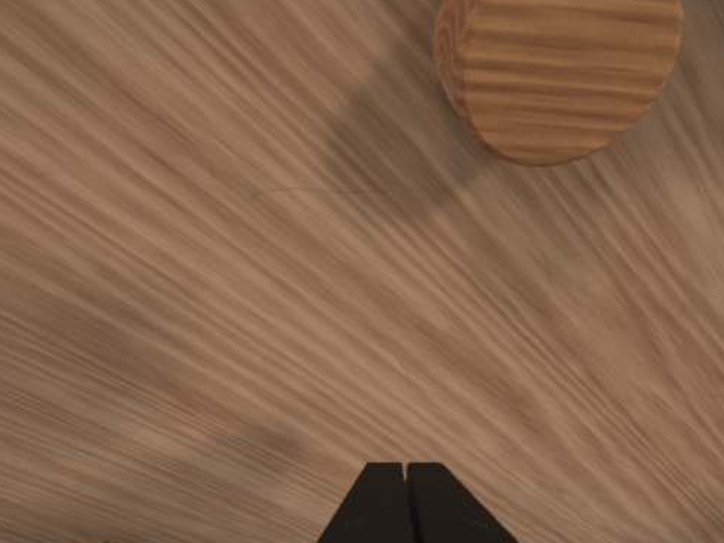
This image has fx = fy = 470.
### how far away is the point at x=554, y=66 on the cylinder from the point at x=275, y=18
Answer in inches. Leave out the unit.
1.6

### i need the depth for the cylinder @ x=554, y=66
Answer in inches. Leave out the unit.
2.2

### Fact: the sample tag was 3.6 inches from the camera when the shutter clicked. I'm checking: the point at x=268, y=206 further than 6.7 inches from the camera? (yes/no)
No

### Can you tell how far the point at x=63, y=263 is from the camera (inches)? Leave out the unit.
3.8

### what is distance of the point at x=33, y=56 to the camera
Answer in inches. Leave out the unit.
2.9

